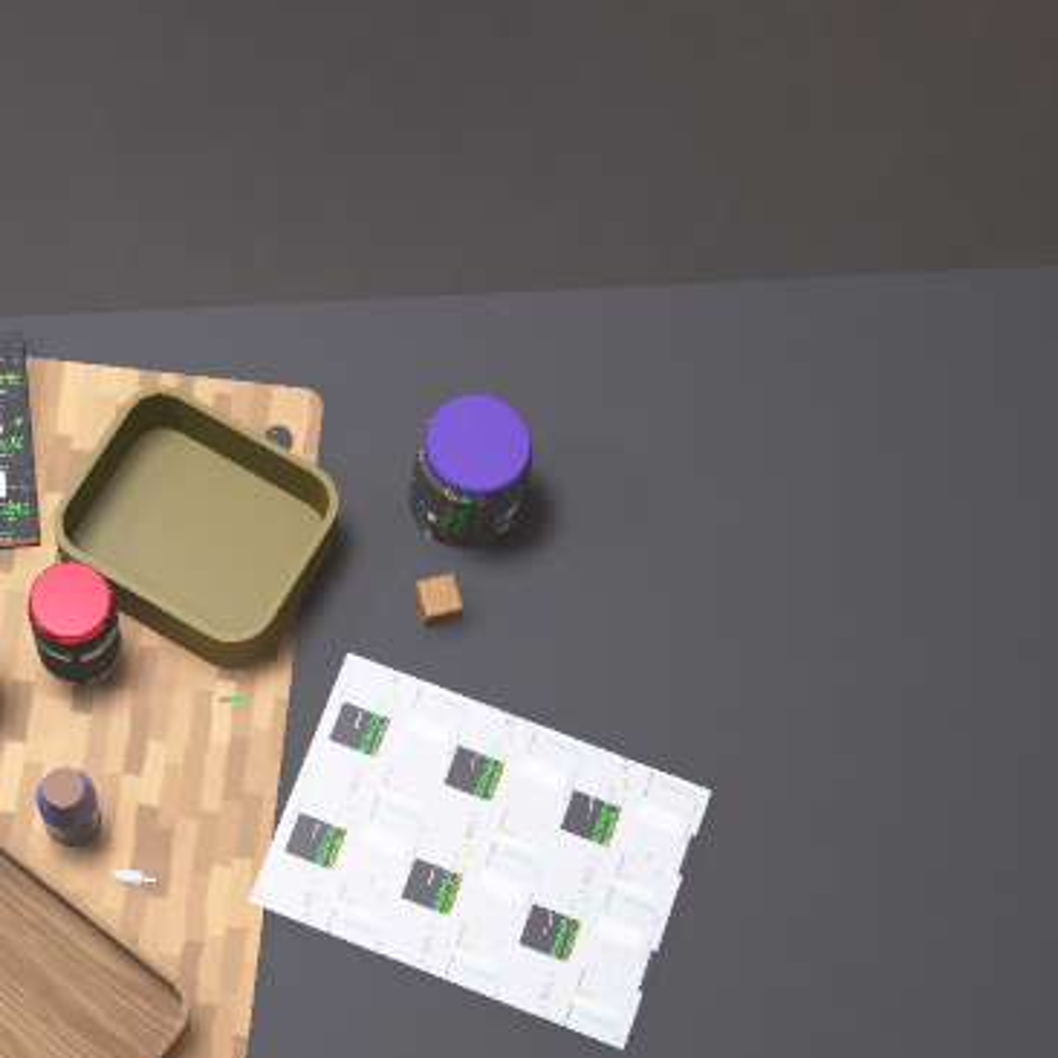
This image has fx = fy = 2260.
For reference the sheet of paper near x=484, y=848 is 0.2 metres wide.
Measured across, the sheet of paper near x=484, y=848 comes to 0.2 metres.
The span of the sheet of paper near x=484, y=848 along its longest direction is 0.28 metres.
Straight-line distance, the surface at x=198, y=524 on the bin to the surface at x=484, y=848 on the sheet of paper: 0.33 metres.
